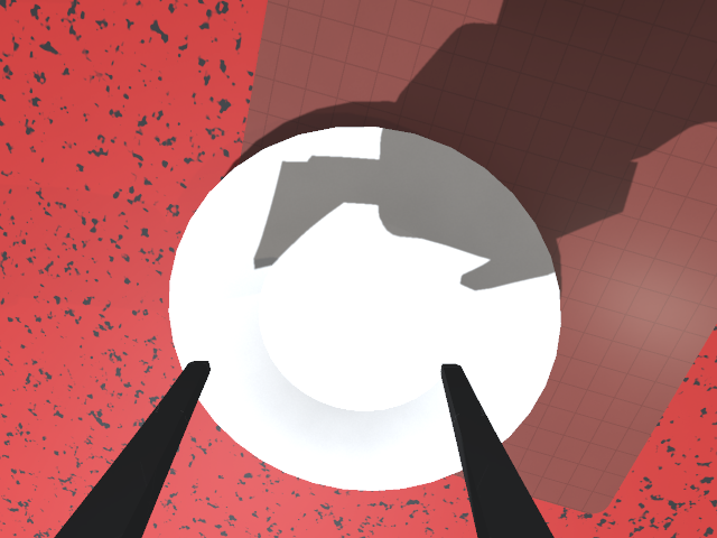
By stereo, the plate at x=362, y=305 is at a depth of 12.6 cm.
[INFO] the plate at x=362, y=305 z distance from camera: 12.6 cm
